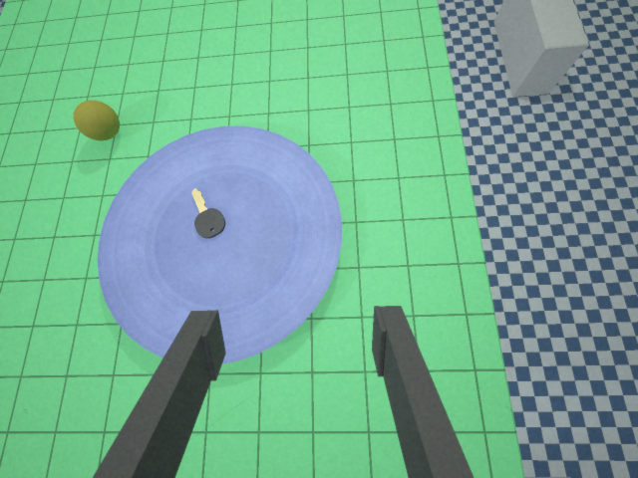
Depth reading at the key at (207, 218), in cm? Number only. 30.1
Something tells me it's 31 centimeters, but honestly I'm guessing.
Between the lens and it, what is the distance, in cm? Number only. 30.1
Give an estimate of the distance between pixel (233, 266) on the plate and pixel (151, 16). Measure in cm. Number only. 35.1
